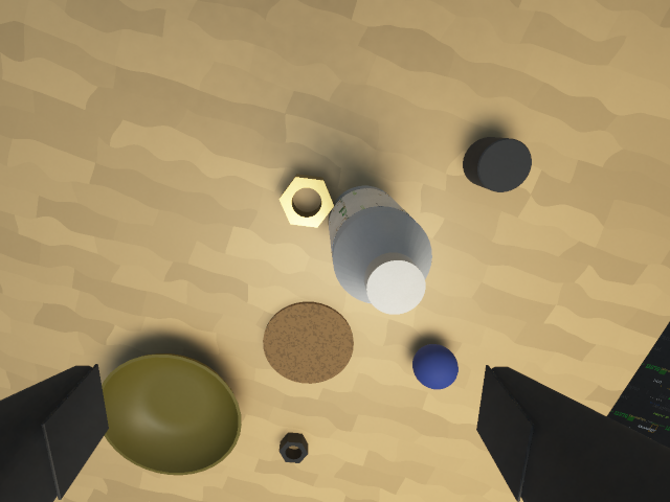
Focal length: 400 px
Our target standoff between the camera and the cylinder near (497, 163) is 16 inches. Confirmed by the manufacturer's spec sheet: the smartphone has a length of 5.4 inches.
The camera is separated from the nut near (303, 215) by 12.9 inches.
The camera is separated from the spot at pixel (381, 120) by 12.8 inches.
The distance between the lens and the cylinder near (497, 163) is 12.1 inches.
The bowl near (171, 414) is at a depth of 15.6 inches.
